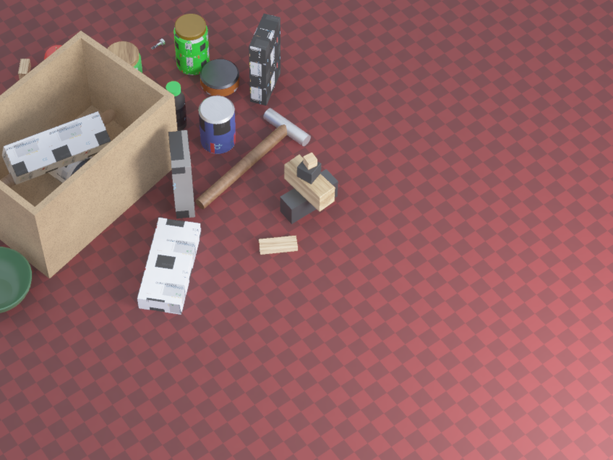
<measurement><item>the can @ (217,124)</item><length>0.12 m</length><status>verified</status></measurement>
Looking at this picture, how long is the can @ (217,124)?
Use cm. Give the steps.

Actual size = 12.0 cm (your figure)
So the length is 12.0 cm.
